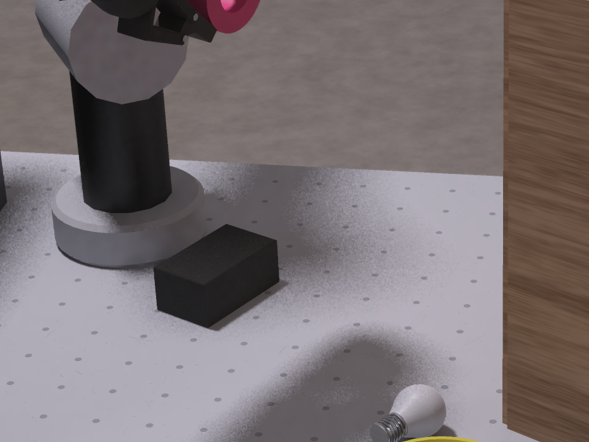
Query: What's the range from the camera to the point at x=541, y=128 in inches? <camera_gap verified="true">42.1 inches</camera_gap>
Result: 42.1 inches
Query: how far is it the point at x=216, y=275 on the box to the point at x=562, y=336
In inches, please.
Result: 11.2 inches
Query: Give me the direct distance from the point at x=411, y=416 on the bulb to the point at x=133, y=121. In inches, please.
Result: 13.6 inches
